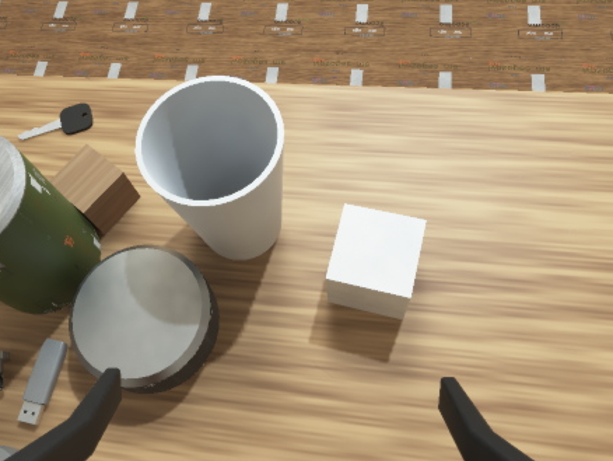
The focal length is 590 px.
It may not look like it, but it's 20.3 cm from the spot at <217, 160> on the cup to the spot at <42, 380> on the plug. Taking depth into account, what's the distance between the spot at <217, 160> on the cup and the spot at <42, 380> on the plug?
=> 20.3 cm
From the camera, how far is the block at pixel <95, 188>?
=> 43.2 cm
